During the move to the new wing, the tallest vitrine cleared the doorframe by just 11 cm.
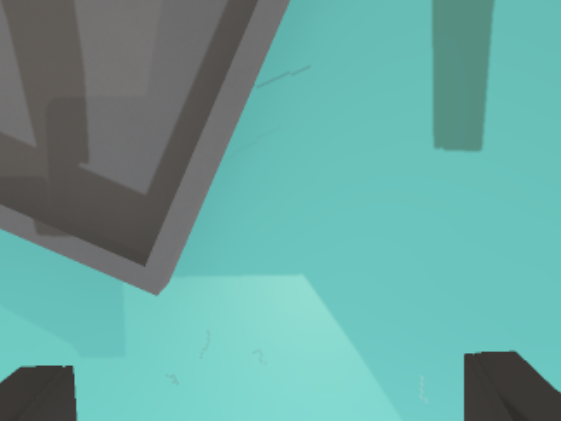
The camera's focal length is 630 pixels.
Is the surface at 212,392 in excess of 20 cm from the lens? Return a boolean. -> False
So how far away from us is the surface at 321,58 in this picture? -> 15.7 cm
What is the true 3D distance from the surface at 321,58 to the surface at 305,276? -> 5.6 cm
